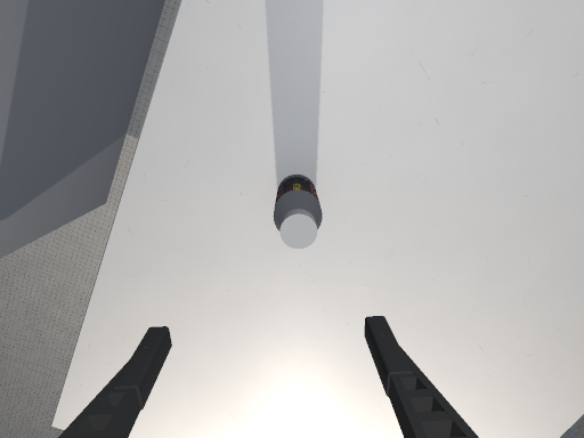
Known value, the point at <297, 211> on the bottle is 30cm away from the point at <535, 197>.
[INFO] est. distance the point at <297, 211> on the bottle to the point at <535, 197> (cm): 30
